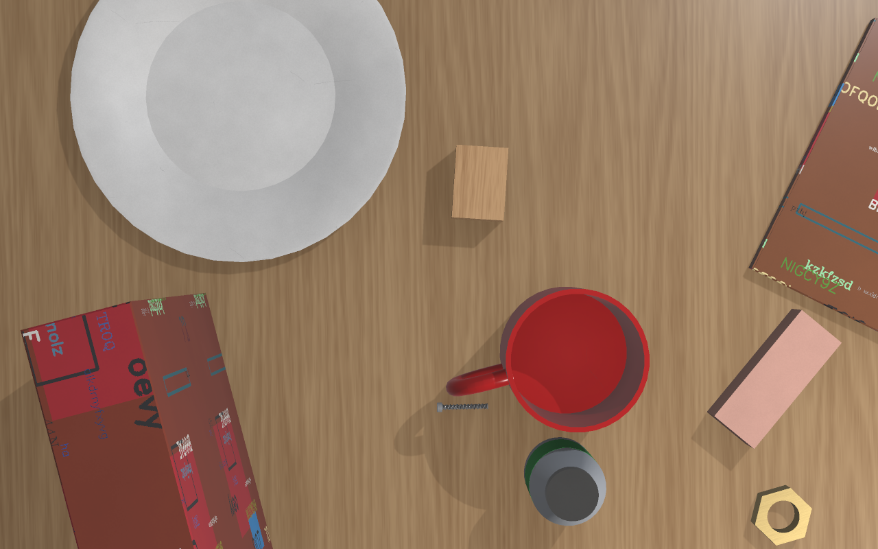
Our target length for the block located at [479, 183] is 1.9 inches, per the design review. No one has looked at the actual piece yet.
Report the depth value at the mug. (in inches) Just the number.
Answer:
47
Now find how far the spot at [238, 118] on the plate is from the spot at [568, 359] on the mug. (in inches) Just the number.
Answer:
10.2
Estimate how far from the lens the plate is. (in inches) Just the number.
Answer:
47
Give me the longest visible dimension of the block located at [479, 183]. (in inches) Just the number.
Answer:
1.8
